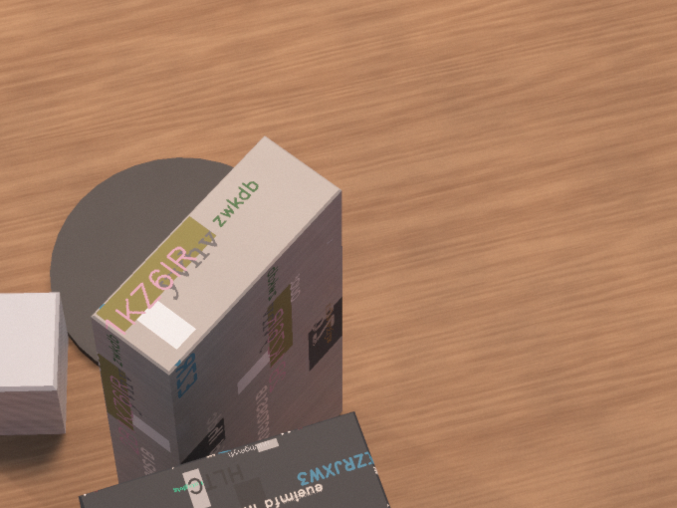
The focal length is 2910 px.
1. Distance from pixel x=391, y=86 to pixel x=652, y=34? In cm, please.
11
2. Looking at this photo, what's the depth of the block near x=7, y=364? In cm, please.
107.1
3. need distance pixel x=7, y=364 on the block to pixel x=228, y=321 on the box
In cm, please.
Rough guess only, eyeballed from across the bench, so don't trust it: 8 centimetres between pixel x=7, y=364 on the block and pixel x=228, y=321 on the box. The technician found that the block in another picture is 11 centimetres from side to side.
15.7
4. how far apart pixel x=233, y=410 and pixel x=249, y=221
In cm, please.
8.1
